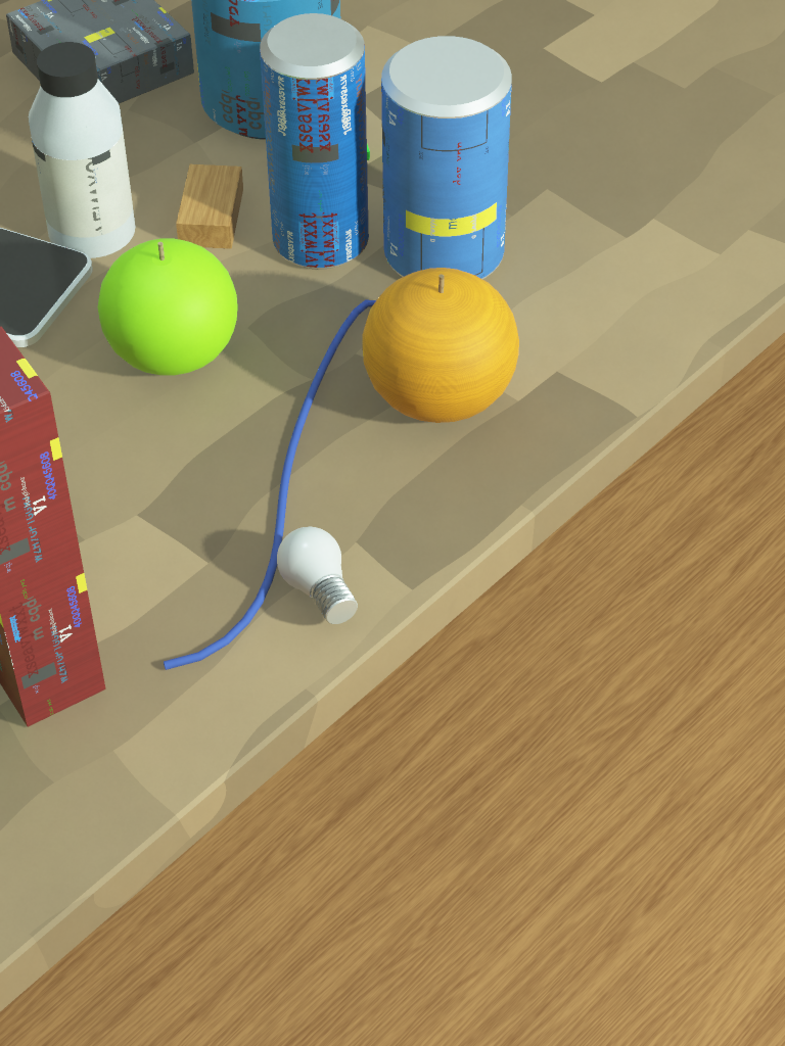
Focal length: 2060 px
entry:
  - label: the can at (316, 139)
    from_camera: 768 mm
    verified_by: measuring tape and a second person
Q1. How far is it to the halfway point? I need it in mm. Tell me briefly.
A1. It works out to 384 mm.

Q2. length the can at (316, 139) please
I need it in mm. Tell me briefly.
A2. 101 mm end to end.

